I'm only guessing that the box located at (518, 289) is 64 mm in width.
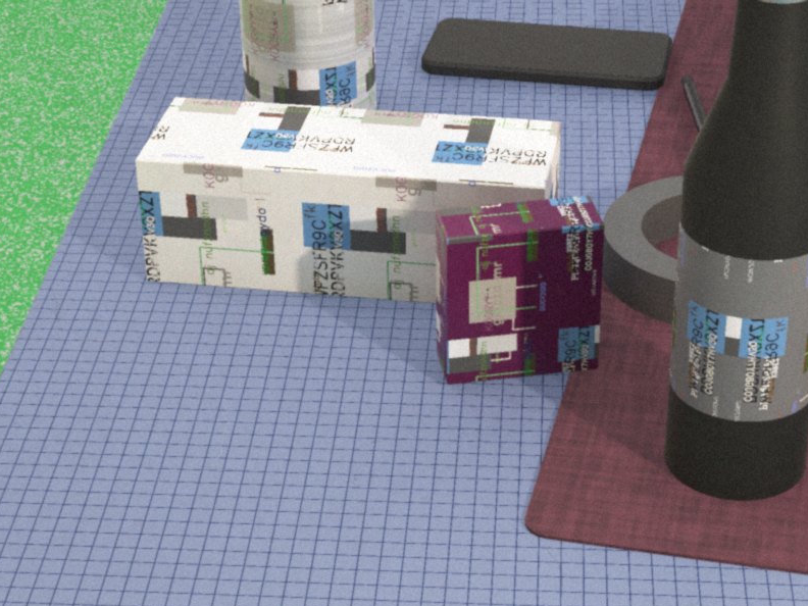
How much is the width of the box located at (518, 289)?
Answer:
about 73 mm
